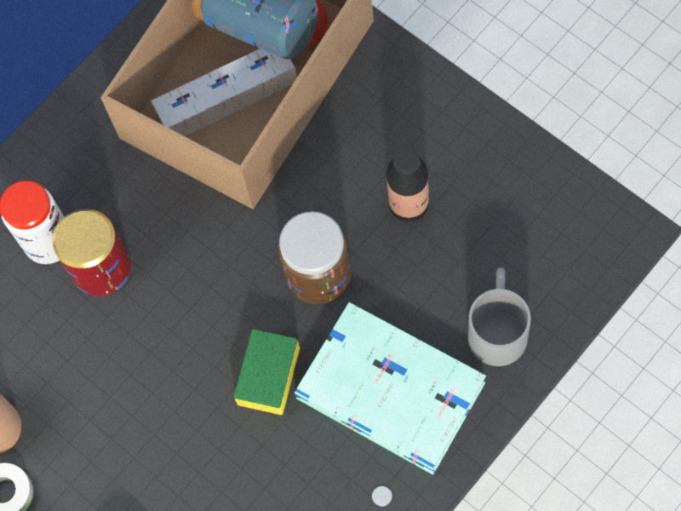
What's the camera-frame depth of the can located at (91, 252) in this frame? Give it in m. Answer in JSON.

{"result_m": 1.87}

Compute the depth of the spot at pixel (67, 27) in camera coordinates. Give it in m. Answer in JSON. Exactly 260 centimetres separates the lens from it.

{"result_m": 2.6}

